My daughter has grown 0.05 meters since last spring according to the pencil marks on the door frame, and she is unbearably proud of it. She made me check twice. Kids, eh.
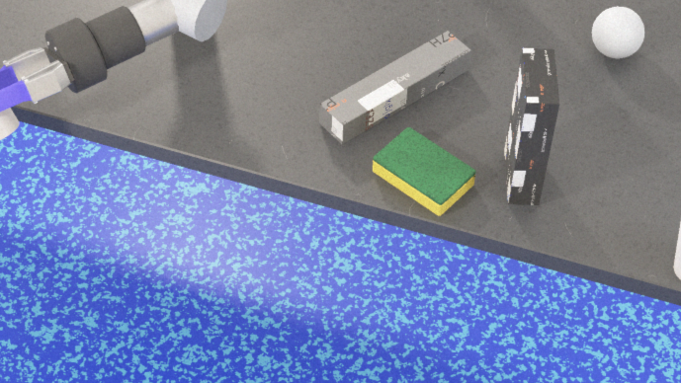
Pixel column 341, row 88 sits 1.88 meters from the camera.
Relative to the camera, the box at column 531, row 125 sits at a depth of 1.66 meters.
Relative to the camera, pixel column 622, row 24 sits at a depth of 1.88 meters.
